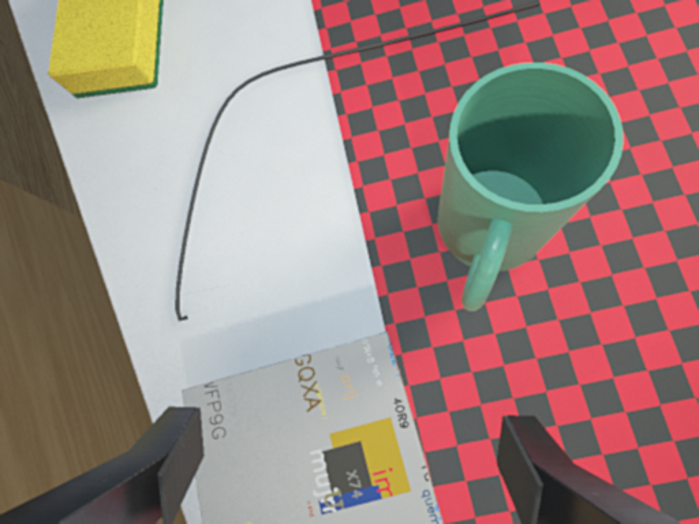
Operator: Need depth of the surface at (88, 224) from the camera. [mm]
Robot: 342
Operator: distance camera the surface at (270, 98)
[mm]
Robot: 347
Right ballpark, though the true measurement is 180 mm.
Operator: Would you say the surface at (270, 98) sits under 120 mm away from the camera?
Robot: No
